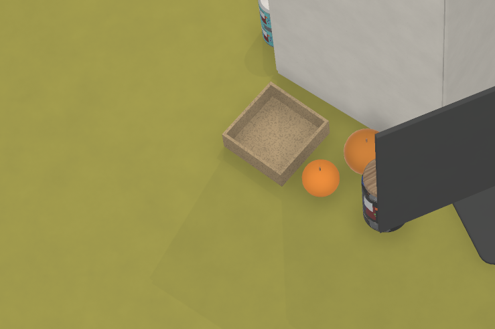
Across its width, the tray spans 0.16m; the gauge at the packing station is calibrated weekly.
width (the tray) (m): 0.16
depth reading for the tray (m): 3.9
